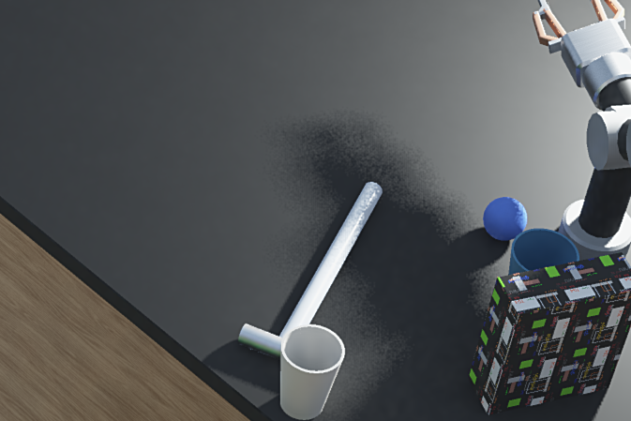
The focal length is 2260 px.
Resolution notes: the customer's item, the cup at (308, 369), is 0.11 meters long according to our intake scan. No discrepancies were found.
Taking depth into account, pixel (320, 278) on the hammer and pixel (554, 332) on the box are 0.32 meters apart.
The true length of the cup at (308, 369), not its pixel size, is 0.11 meters.
